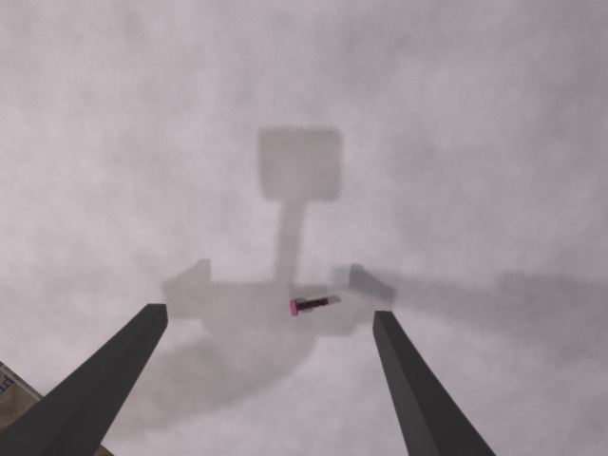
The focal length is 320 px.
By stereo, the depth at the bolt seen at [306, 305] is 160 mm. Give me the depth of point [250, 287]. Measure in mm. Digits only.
163
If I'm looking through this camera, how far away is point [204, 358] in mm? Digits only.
176
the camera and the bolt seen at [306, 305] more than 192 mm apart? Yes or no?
no
